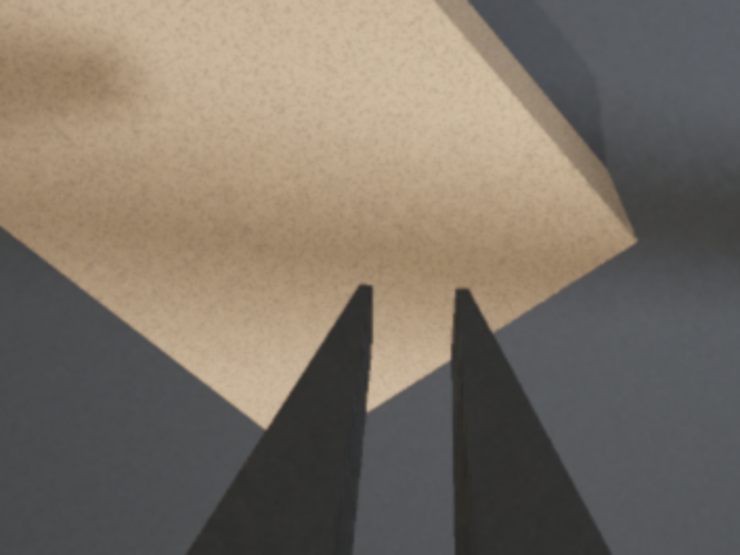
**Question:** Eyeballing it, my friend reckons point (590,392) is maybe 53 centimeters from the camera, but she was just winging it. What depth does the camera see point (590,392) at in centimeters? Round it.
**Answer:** 37

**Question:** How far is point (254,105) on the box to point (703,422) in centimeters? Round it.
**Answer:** 27

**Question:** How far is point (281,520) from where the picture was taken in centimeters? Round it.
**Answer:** 9

